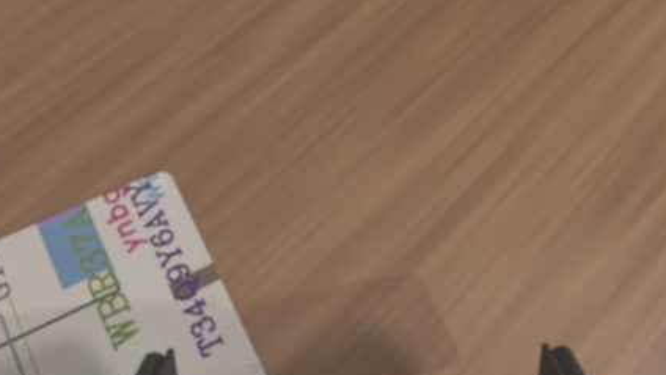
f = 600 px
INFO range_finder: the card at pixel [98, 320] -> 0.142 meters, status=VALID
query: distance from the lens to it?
0.142 meters
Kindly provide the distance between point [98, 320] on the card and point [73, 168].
roughly 0.039 meters
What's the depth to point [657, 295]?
roughly 0.156 meters
